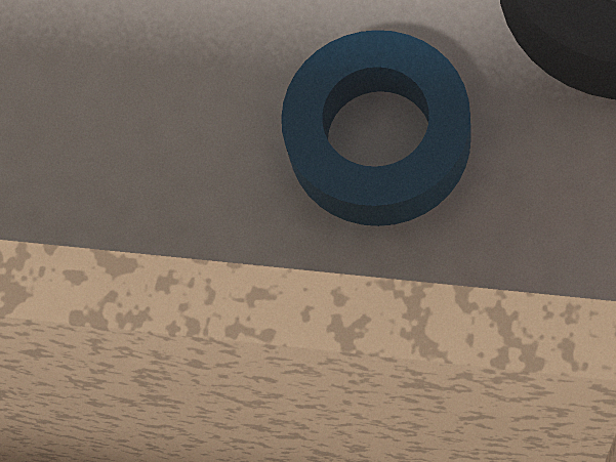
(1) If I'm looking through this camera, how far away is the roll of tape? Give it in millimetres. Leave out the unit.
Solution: 500
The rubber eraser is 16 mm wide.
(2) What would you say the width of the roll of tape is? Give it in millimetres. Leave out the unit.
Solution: 56
